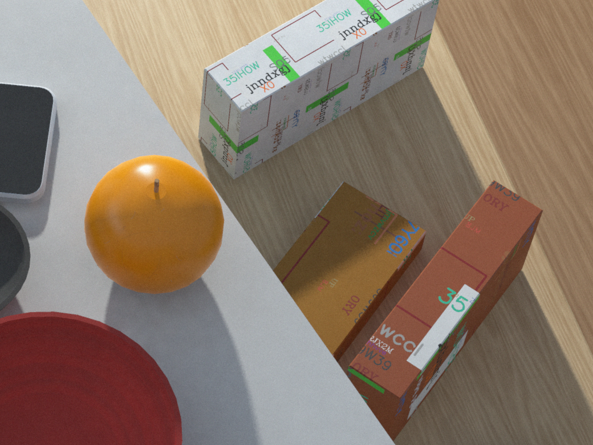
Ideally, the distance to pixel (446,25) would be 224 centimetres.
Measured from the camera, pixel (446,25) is 248 centimetres away.
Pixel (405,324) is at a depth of 135 centimetres.
